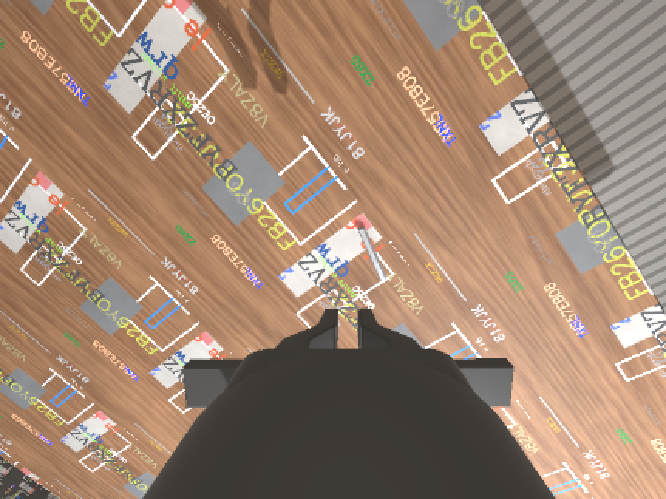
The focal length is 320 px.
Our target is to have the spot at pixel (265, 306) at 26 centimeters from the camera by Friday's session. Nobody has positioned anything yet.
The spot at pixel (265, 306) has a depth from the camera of 29.1 centimeters.
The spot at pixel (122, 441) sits 39.6 centimeters from the camera.
